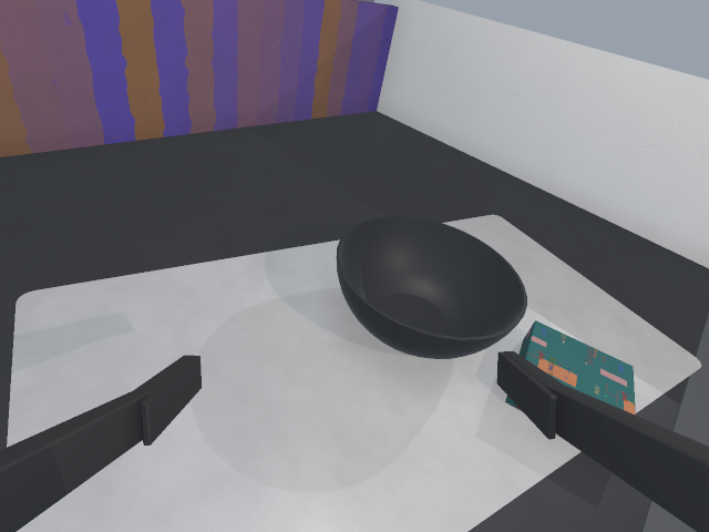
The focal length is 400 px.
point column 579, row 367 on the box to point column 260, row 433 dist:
305 millimeters
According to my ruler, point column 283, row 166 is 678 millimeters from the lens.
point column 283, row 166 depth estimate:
678 millimeters
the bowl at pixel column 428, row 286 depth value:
473 millimeters
